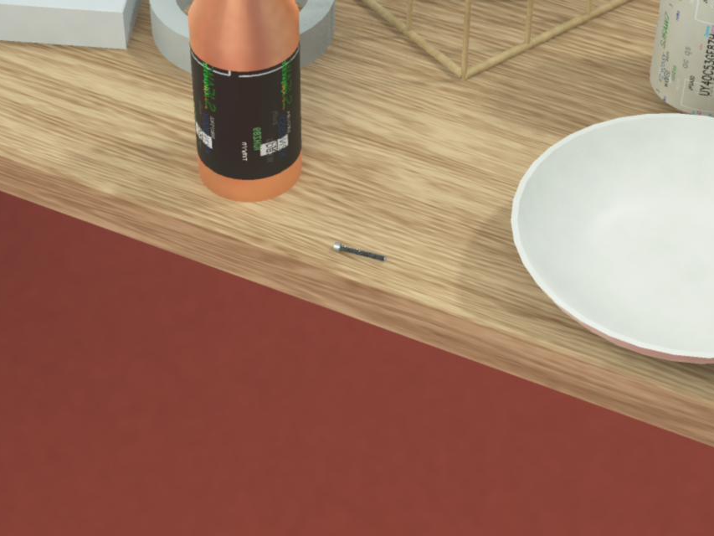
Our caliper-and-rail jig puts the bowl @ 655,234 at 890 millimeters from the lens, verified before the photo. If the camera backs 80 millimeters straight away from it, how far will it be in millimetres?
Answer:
970 millimeters
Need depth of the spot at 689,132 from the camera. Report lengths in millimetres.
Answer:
904 millimeters
